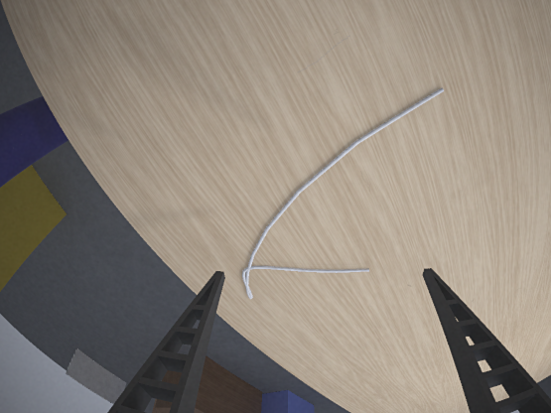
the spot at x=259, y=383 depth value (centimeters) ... 228.7
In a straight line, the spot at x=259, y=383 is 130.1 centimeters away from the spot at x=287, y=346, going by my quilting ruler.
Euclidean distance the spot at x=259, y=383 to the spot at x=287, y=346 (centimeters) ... 130.1
